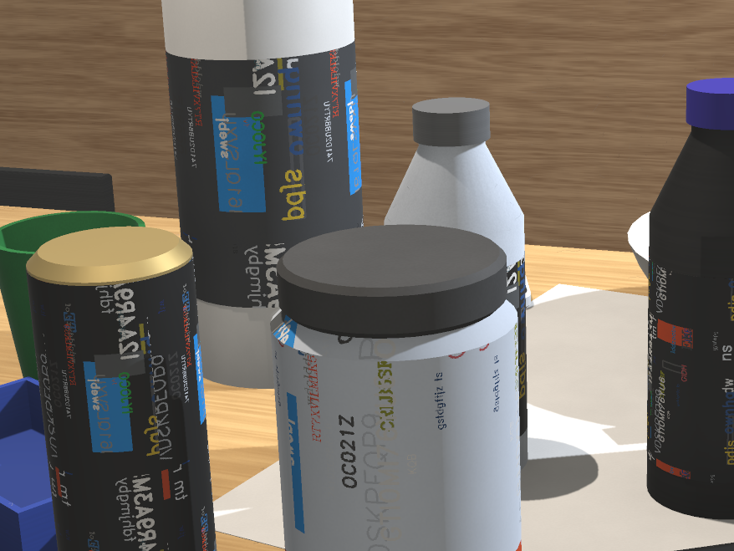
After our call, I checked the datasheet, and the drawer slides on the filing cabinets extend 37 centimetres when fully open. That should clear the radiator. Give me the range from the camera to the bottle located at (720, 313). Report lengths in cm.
59
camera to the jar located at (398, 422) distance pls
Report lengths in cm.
46
